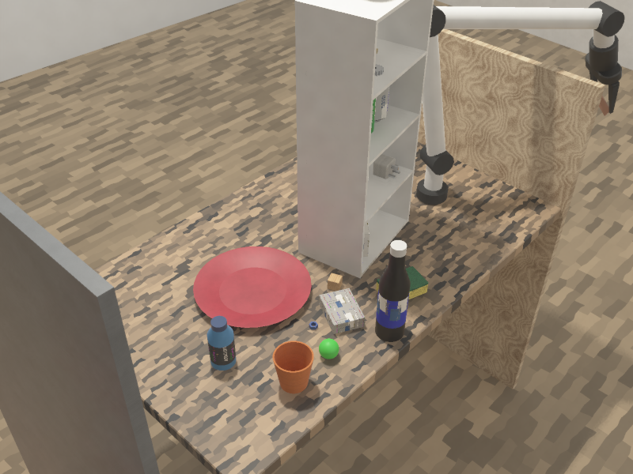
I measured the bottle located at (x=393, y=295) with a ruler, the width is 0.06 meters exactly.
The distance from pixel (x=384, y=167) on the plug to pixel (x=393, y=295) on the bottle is 0.37 meters.
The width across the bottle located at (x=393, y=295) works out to 0.06 meters.
